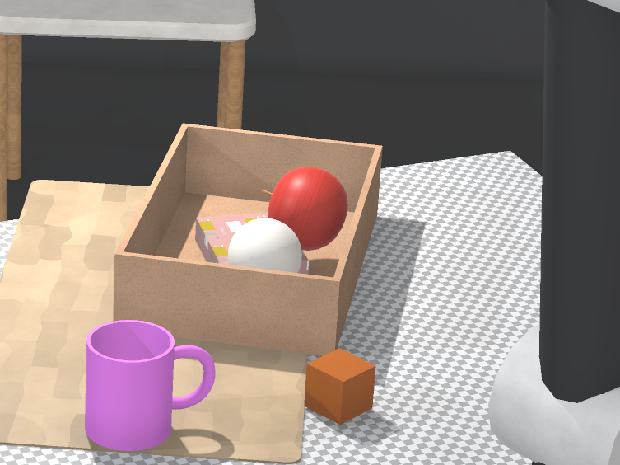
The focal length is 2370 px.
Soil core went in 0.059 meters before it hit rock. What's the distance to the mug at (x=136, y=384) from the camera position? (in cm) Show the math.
Actual span ≈ 10.8 cm
Opposite edges: (86, 384), (212, 387)
Span in pixels = √((212 − 86)² + (387 − 384)²) = 126 px
Depth = focal length × actual span ÷ span in pixels = 2370 × 10.8 ÷ 126 = 203.1 cm
